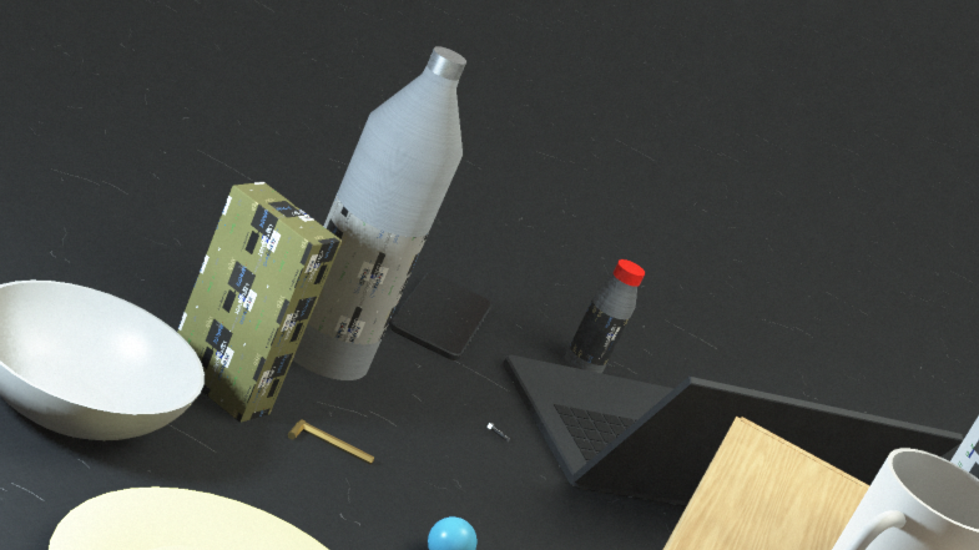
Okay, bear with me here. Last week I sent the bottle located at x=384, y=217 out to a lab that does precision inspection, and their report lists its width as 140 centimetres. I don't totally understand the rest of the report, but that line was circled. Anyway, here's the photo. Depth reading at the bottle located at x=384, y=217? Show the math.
140 centimetres can't be right, so I'll go by the picture.
Actual size ≈ 8.6 cm
Edge pixels: (338, 192), (428, 231)
Size in the image = √((428 - 338)² + (231 - 192)²) = 98 px
Focal length ≈ 1890 px
Distance from the camera = focal length × actual size / size in the image = 1890 × 8.6 / 98 = 165.9 cm
